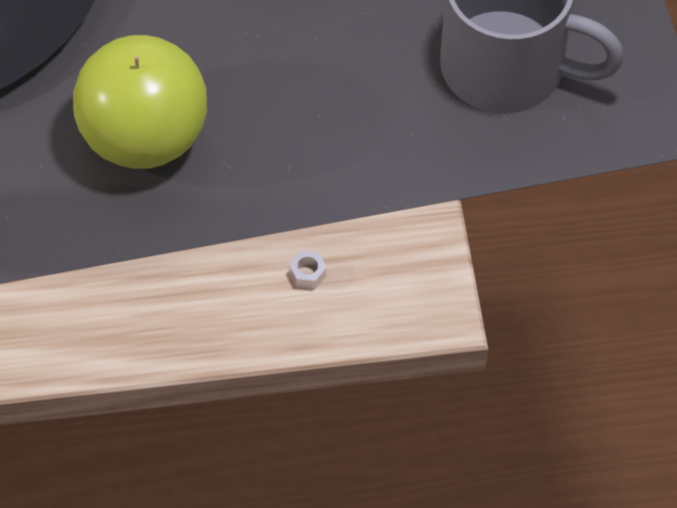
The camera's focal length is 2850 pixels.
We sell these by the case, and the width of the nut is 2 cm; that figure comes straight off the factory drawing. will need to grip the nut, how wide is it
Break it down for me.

True size ≈ 2.0 cm (from the question)
No estimate is needed, so the answer is 2.0 cm.
